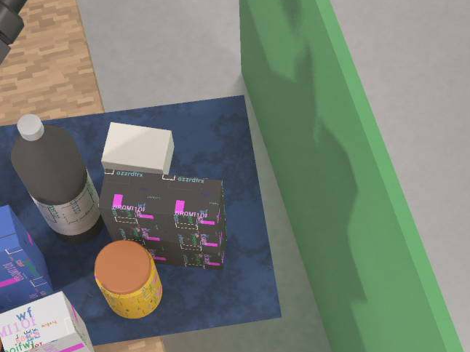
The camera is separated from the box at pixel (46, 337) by 111.4 cm.
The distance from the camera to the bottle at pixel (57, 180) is 112.7 cm.
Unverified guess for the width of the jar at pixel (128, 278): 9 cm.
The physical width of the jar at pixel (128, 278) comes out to 8.3 cm.
